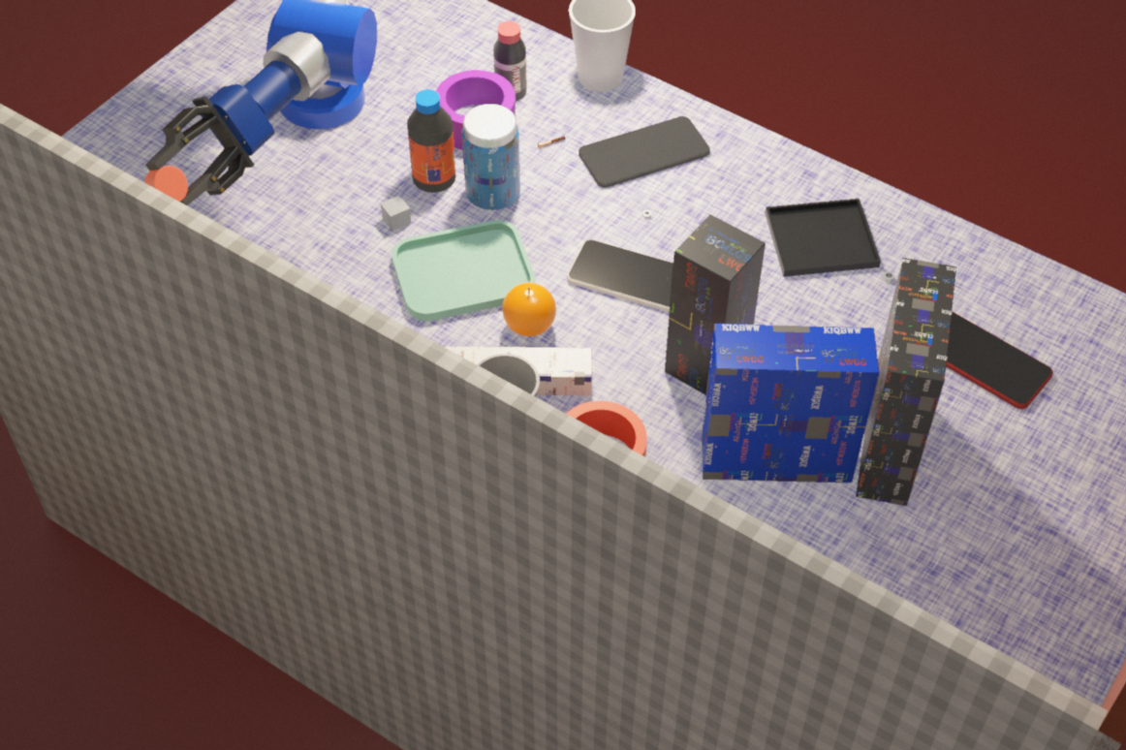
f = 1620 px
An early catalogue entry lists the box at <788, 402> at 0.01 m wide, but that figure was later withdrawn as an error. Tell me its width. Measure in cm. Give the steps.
Distance from the camera ~ 168.3 cm
Edges: (705, 401), (870, 405)
Span in the image = sqrt((870 - 705)**2 + (405 - 401)**2) = 165 px
Real span = distance from the camera * span in the image / focal length = 168.3 * 165 / 1620 = 17.1 cm
